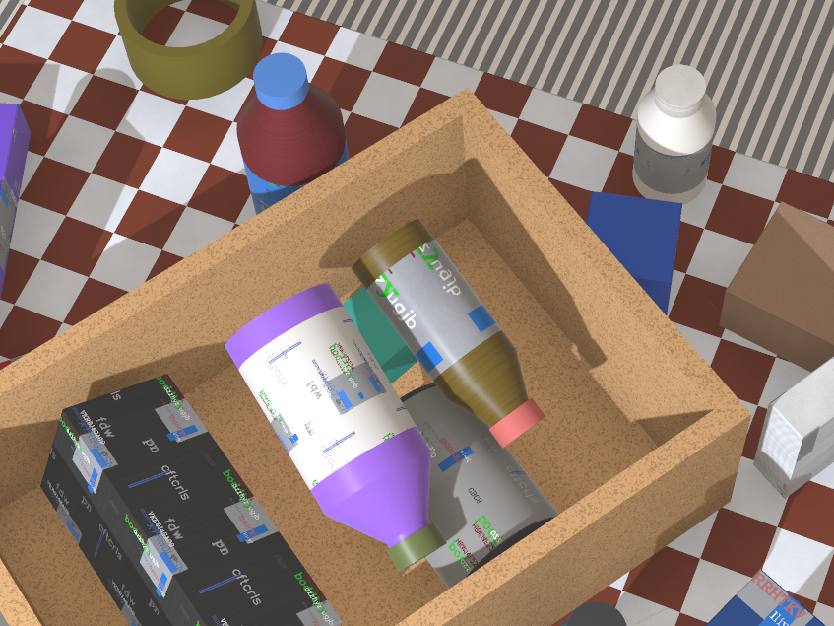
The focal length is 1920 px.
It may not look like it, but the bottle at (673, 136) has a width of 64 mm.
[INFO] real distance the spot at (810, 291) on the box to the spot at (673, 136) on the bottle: 171 mm
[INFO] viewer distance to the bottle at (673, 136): 1593 mm
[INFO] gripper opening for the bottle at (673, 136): 64 mm
